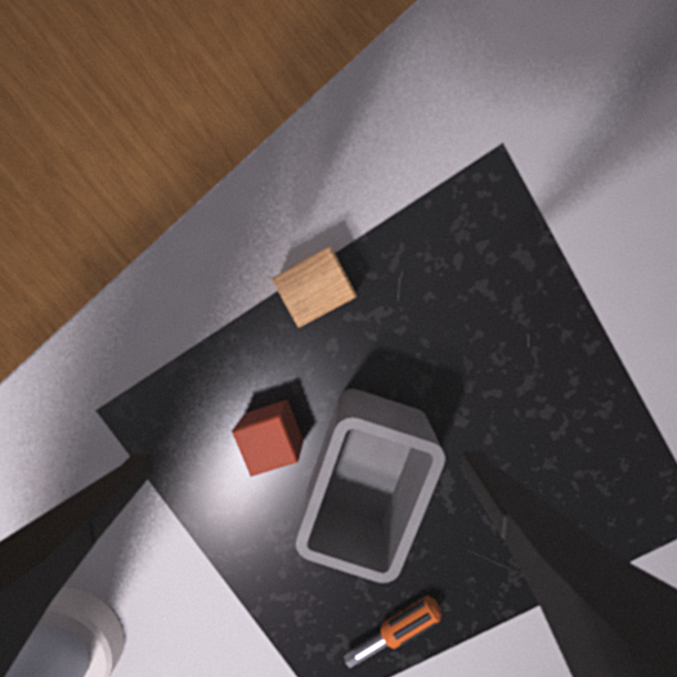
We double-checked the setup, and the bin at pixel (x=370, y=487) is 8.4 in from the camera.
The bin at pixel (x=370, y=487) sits 8.4 in from the camera.
